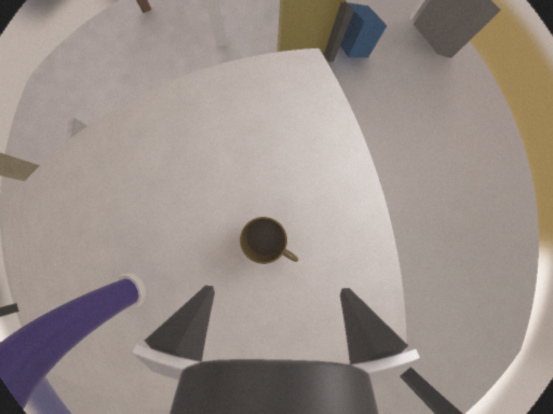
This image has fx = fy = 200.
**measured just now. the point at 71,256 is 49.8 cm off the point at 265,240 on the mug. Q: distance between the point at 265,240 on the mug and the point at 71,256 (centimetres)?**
49.8

